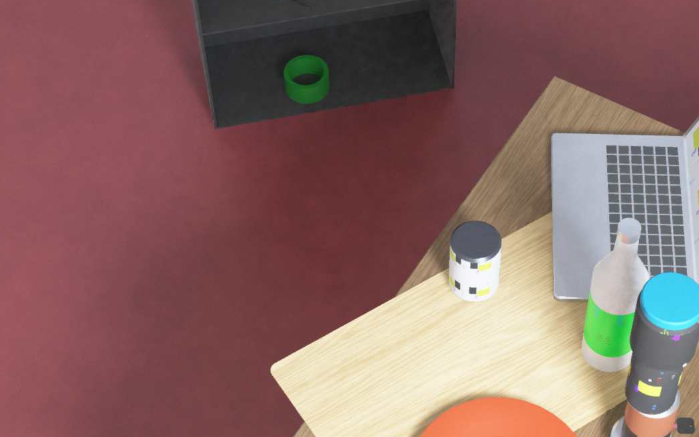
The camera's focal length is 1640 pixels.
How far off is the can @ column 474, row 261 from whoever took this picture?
233 cm
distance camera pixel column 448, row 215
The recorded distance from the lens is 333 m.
333 m can't be right. It looks like about 333 cm.
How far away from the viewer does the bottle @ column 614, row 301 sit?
220 cm
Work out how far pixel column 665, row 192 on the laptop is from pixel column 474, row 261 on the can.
37 cm
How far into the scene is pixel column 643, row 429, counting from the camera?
216 cm
